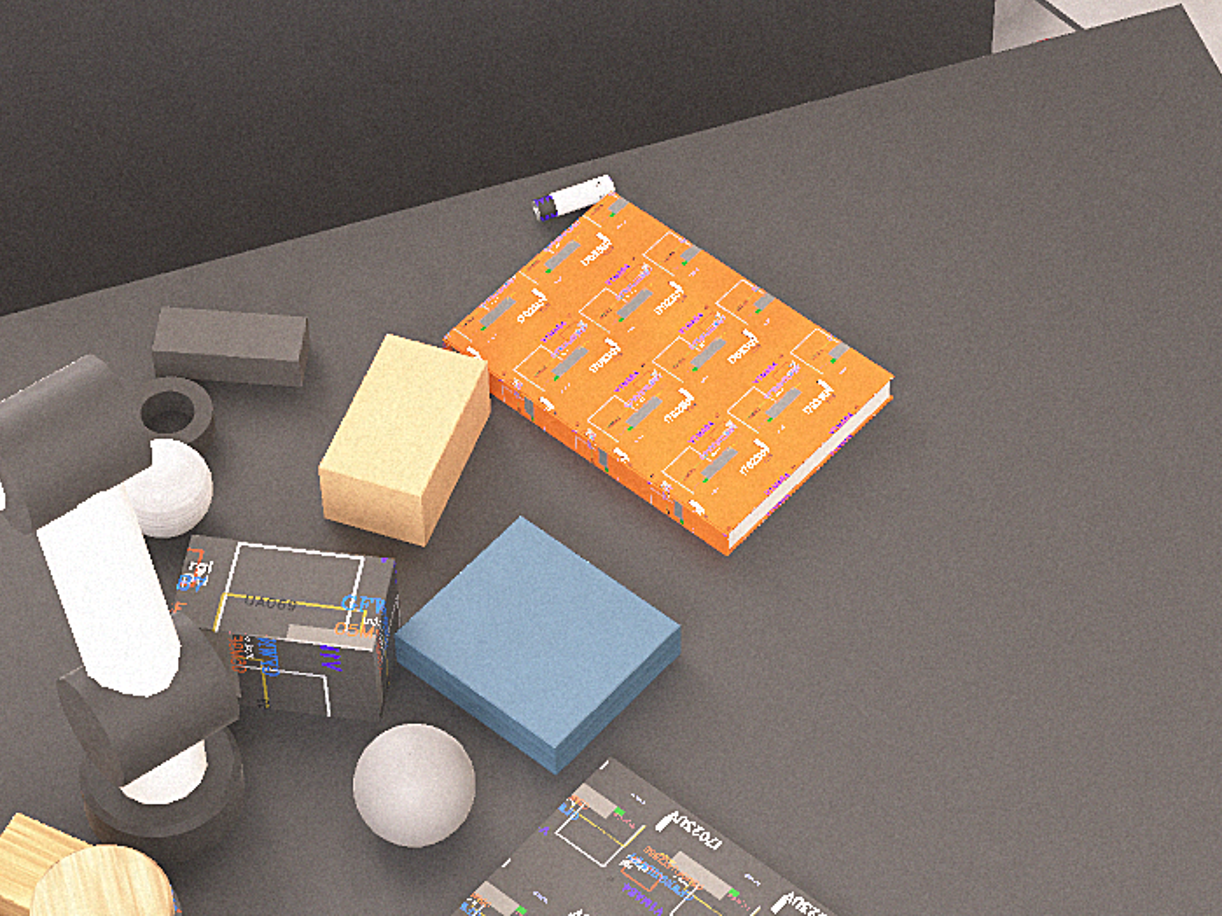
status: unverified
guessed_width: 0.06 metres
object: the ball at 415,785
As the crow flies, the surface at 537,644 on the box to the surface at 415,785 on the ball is 0.13 metres.
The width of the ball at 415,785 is 0.07 metres.
